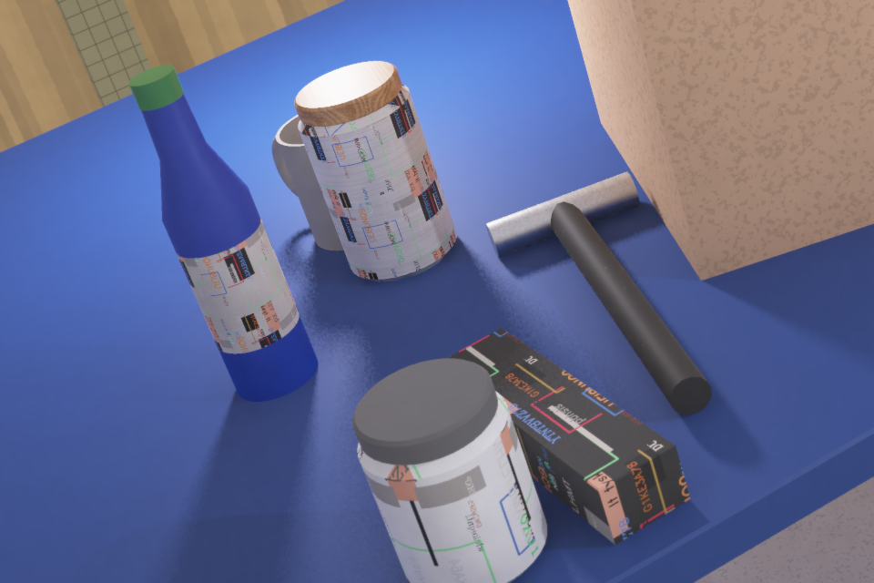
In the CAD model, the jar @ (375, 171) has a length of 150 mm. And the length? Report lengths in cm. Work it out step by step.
Physical span = 15.0 cm, as given
So the length is 15.0 cm.
